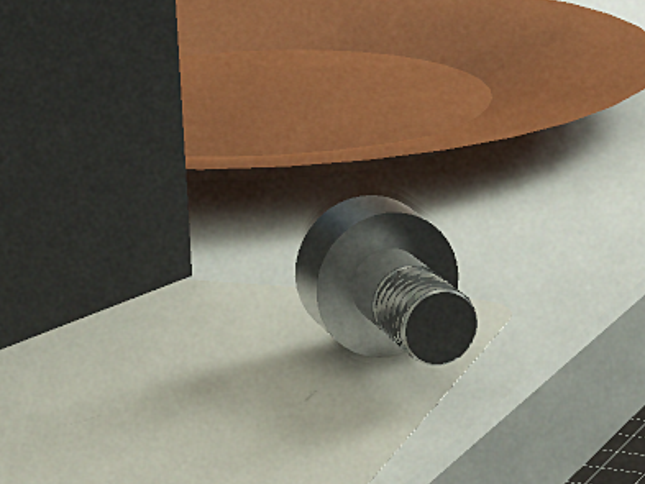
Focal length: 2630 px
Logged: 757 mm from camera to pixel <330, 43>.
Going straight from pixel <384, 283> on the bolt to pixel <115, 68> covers 83 mm.
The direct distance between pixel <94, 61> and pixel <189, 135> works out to 135 mm.
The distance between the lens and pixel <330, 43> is 757 mm.
